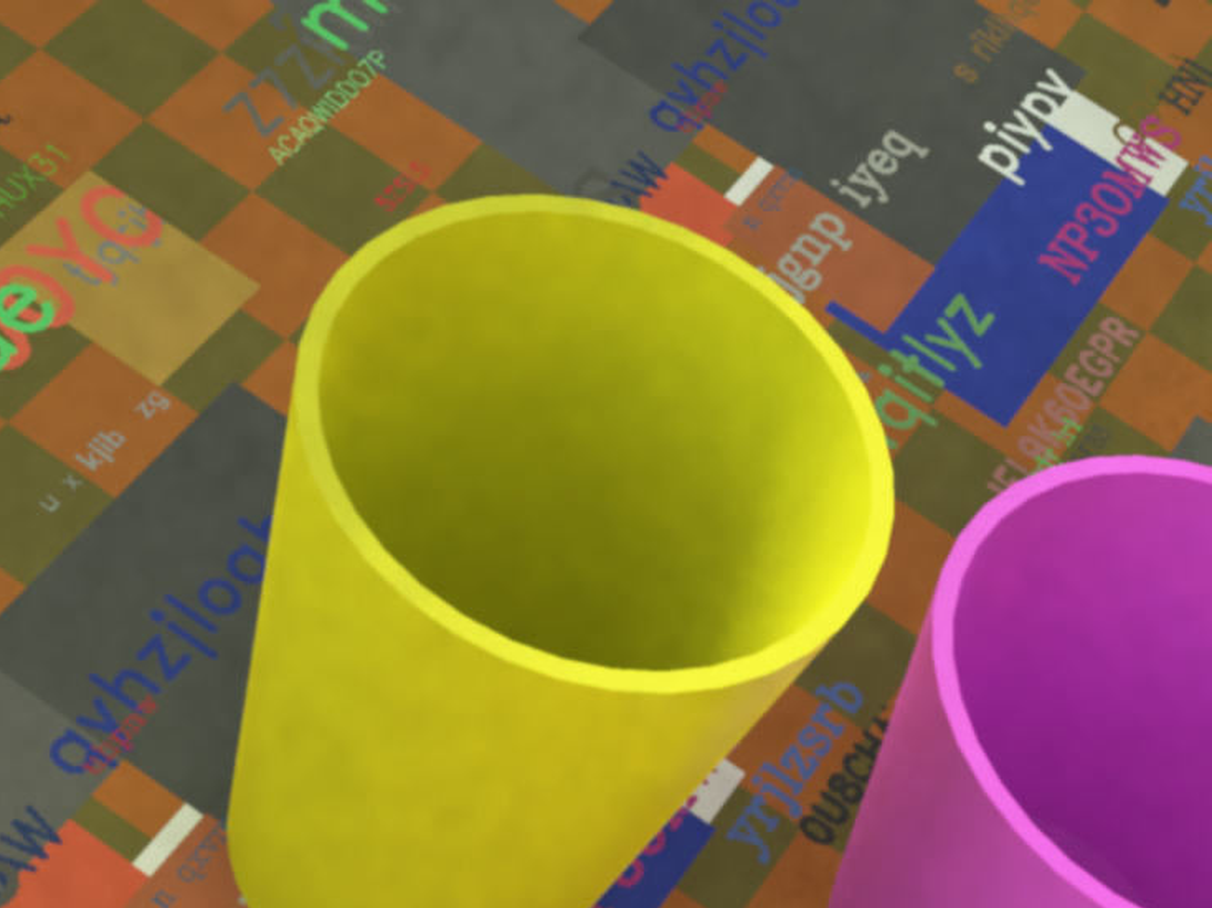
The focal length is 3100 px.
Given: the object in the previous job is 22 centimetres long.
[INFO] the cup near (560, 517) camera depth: 47 centimetres
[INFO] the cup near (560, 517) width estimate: 8 centimetres
